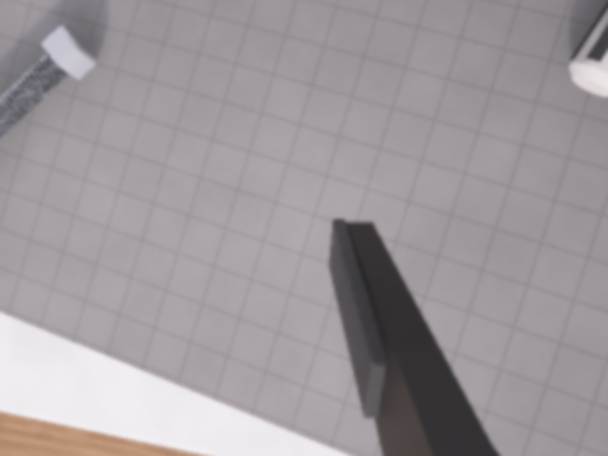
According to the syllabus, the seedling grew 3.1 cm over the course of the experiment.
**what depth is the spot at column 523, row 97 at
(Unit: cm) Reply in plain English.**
21.2 cm from the camera.

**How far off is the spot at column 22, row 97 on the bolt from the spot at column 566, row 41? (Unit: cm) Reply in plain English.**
Roughly 19.6 cm.

